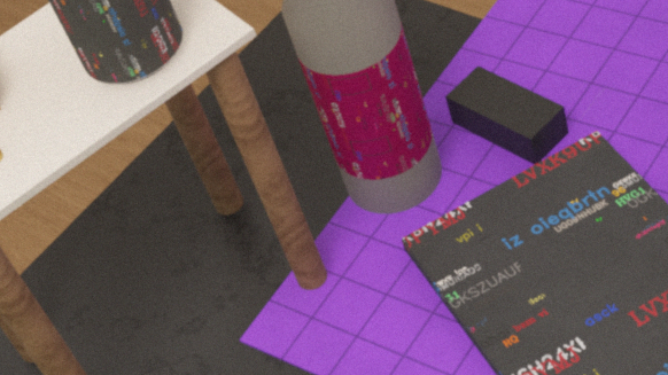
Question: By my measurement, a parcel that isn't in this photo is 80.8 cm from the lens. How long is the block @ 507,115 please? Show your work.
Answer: Depth: about 108.7 cm
Edges: (454, 87), (559, 141)
Size in pixels = sqrt((559 - 454)^2 + (141 - 87)^2) = 118 px
Focal length: about 1420 px
Physical size = depth * size in pixels / focal length = 108.7 * 118 / 1420 = 9.0 cm
